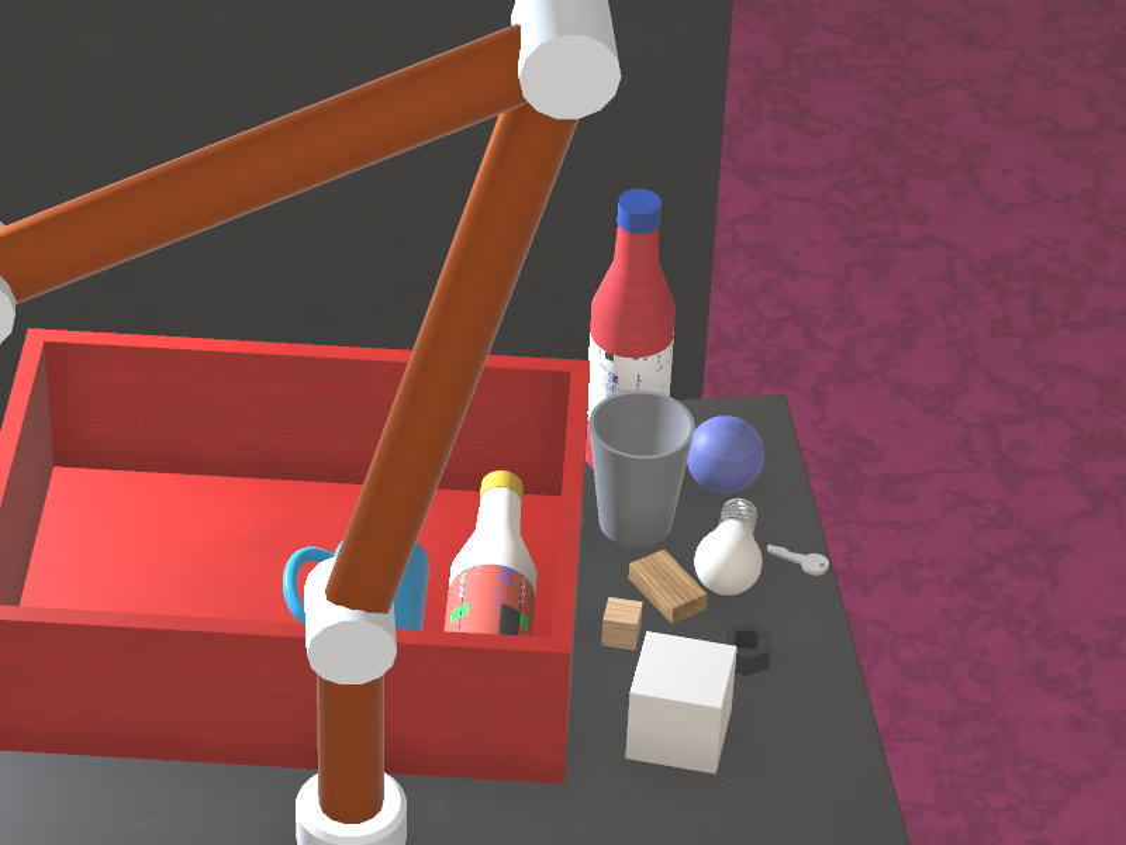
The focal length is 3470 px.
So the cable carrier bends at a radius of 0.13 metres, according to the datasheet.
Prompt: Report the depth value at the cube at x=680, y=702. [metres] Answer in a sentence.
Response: The cube at x=680, y=702 has a depth from the camera of 2.28 metres.

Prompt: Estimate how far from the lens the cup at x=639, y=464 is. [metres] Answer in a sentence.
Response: Relative to the camera, the cup at x=639, y=464 sits at a depth of 2.43 metres.

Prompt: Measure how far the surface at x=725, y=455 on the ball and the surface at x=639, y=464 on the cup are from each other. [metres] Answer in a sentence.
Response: As the crow flies, the surface at x=725, y=455 on the ball to the surface at x=639, y=464 on the cup is 0.1 metres.

